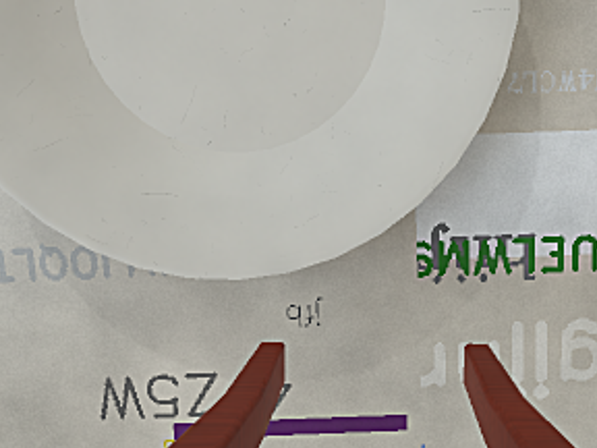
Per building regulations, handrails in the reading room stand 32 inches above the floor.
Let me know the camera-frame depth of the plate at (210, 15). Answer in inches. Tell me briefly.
6.5 inches, roughly.
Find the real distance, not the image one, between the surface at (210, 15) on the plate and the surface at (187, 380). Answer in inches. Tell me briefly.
Around 5.1 inches, point to point.
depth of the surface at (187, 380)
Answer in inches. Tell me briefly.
The camera is 7.6 inches from the surface at (187, 380).
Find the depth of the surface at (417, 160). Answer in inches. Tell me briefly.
Approximately 5.8 inches.
